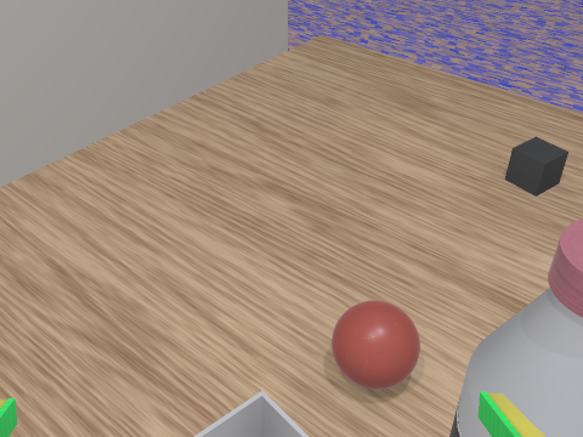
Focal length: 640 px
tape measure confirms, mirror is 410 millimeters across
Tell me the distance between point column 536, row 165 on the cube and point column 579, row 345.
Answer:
~357 millimeters.
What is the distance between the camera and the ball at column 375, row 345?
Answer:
~337 millimeters.
